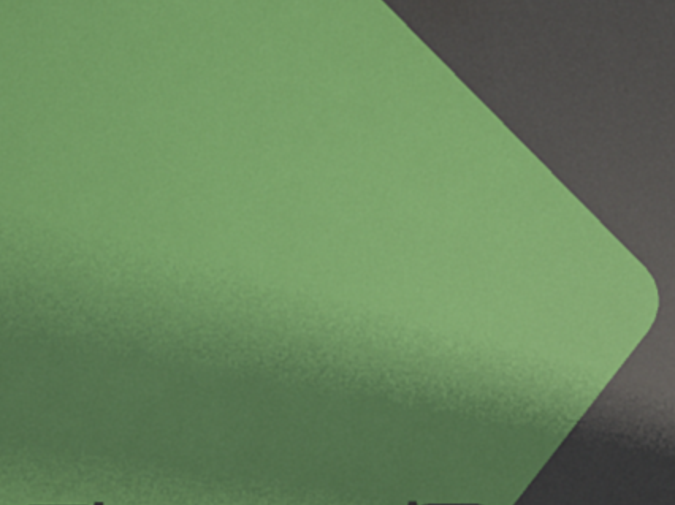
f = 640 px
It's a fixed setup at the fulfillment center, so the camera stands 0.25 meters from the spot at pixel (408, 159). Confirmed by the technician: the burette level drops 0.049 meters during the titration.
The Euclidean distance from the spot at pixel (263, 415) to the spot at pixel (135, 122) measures 0.117 meters.
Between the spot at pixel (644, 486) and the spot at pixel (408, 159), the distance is 0.176 meters.
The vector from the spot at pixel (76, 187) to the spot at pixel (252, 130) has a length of 0.066 meters.
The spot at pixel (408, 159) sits 0.25 meters from the camera.
